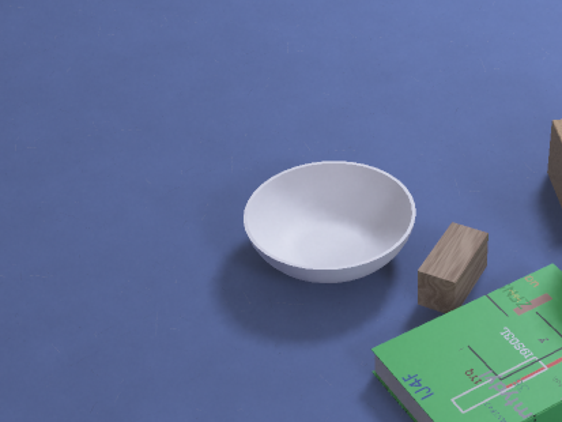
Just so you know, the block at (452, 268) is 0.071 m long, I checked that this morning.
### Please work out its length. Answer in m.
0.071

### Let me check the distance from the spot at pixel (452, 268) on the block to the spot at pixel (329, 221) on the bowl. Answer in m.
0.137

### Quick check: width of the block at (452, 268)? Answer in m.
0.04

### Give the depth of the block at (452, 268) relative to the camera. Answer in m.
0.844

